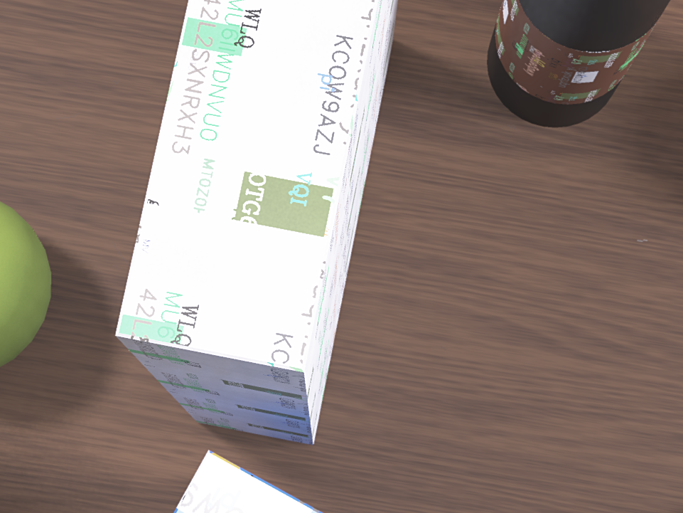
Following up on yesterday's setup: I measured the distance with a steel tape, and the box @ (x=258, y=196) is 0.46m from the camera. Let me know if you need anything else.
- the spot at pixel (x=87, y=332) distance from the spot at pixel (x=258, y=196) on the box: 0.302m
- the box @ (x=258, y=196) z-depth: 0.46m
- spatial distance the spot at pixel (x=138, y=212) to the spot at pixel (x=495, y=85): 0.167m
